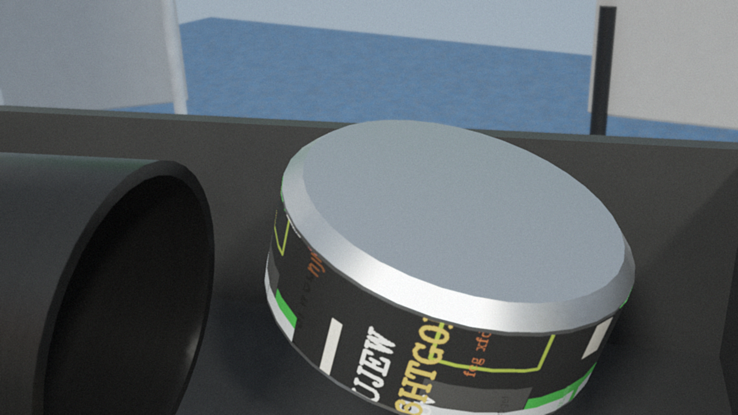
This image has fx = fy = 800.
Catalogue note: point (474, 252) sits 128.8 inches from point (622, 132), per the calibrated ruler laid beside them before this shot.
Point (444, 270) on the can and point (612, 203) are 4.4 inches apart.
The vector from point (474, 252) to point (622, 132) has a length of 128.8 inches.
